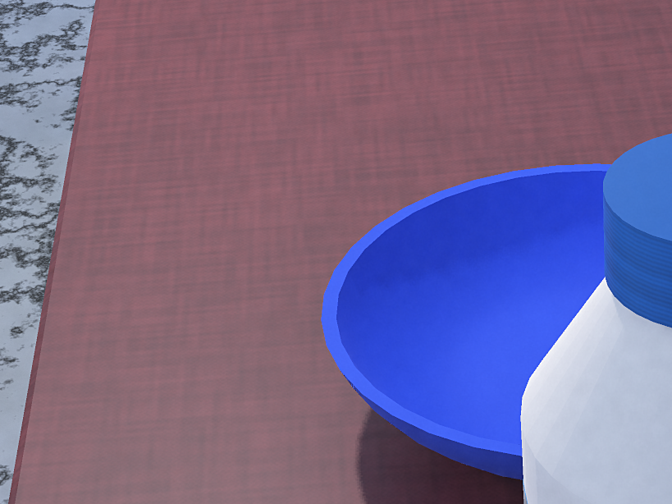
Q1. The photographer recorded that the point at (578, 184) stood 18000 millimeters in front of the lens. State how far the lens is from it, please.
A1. About 463 millimeters, going by the photo. Is 18000 millimeters a typo?

